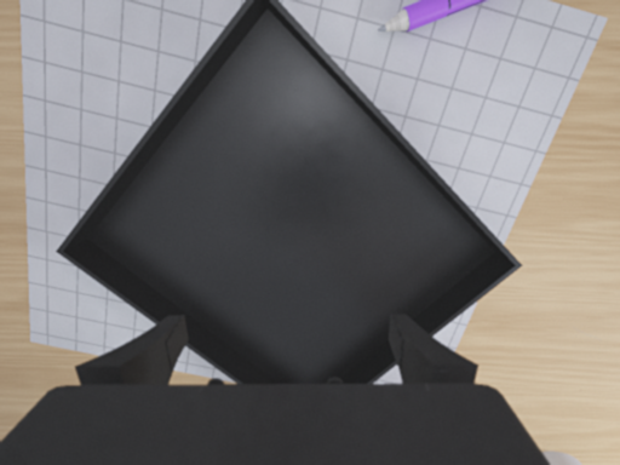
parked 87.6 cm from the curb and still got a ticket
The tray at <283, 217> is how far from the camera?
24.7 cm
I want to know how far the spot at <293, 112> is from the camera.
22.4 cm
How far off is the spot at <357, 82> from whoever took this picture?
22.1 cm
